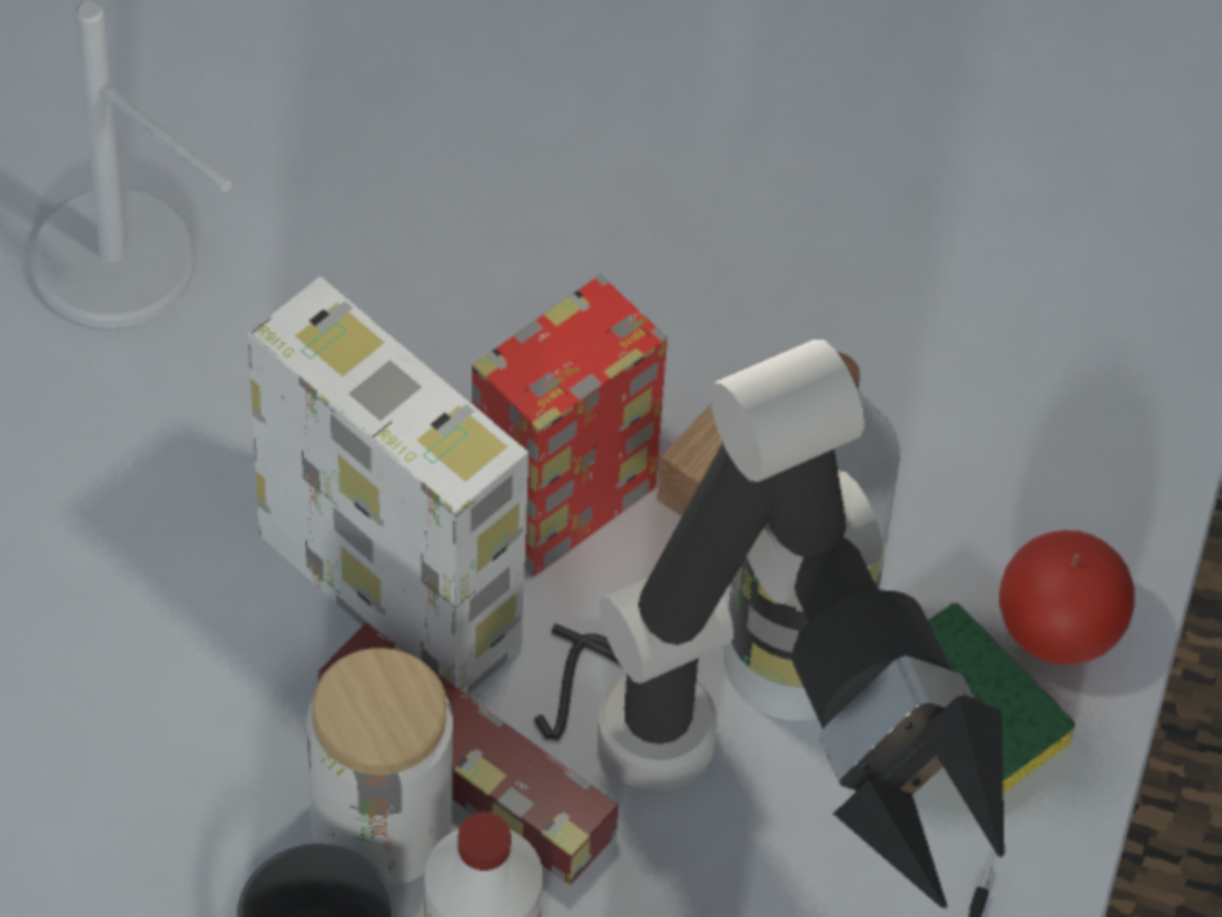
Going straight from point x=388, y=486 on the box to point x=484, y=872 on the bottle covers 0.24 m.
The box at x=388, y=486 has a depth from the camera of 2.65 m.
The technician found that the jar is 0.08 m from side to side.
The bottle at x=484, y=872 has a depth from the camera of 2.55 m.
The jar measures 0.08 m across.
